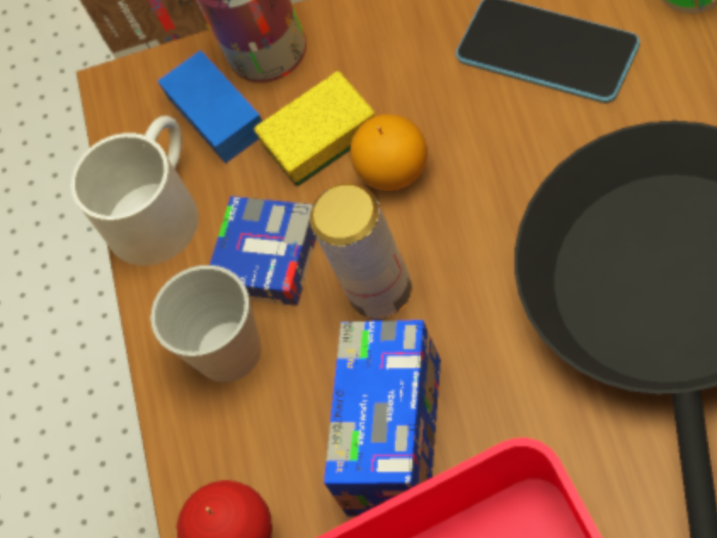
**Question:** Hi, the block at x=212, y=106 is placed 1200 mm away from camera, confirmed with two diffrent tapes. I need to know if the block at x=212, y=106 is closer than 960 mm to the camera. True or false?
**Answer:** False.

